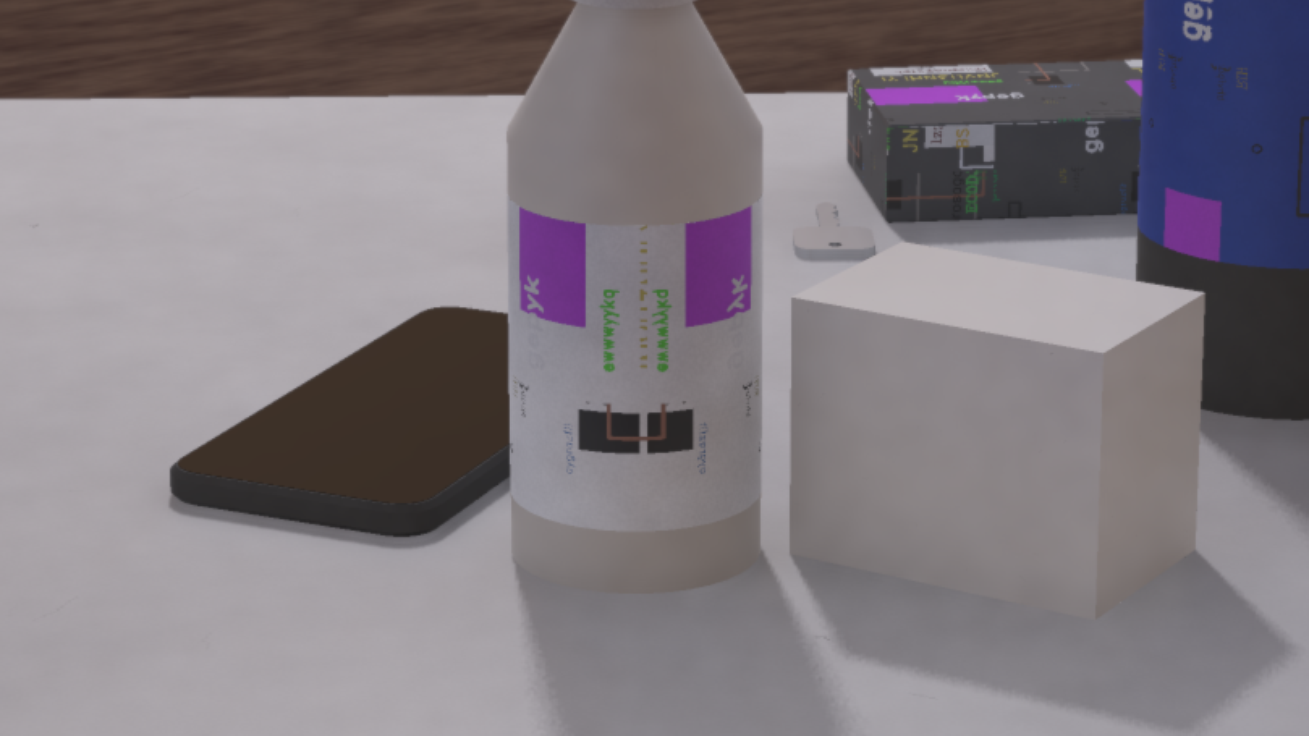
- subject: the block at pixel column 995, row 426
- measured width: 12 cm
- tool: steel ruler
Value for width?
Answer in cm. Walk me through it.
Physical size ≈ 12.0 cm (as stated)
So the width is 12.0 cm.
